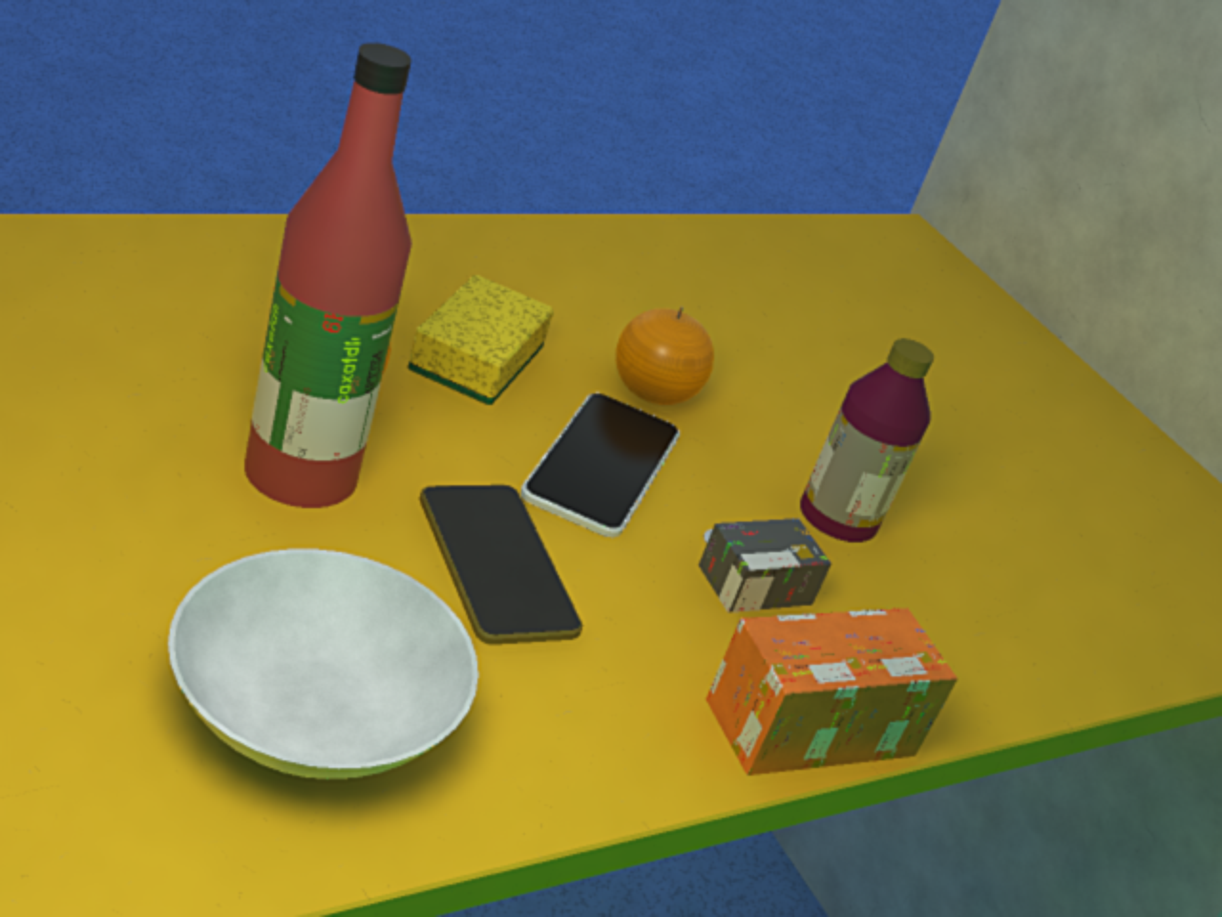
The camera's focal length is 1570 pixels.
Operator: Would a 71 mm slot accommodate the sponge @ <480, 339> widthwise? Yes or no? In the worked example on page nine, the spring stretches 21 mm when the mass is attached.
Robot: No
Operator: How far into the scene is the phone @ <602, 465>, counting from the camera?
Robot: 1140 mm
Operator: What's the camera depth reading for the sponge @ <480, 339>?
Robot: 1176 mm
